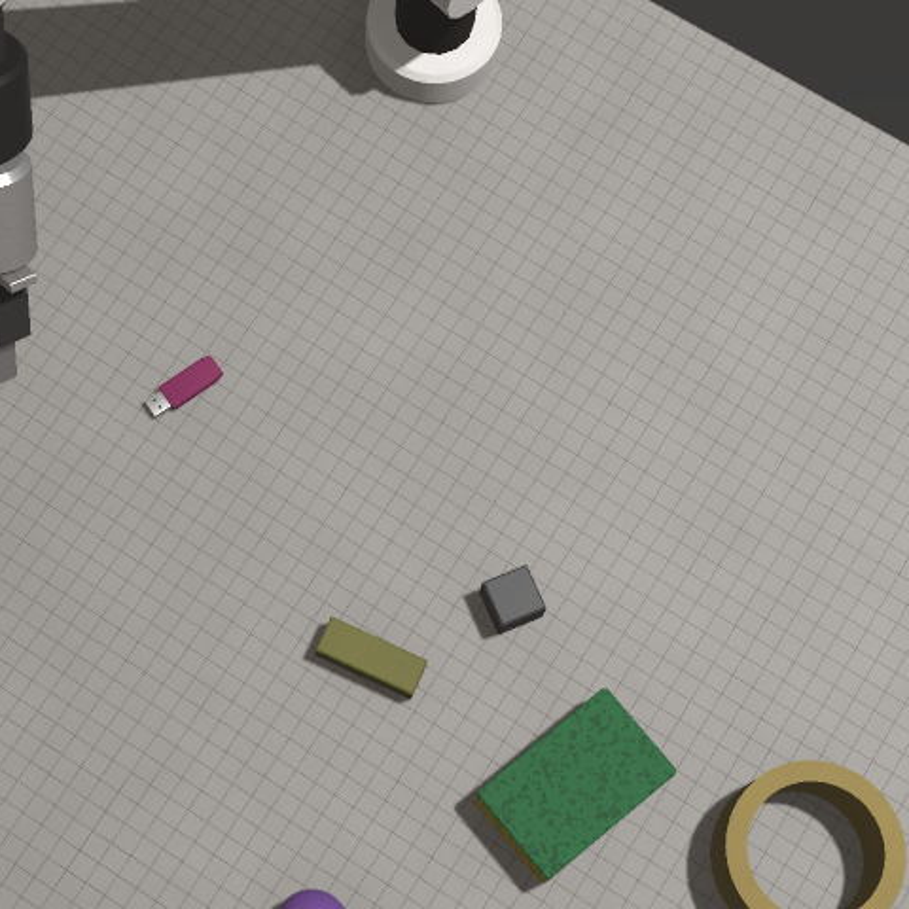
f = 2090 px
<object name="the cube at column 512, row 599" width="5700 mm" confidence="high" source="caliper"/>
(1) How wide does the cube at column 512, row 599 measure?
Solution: It looks closer to 32 mm, so I'd double-check that 5700 mm.
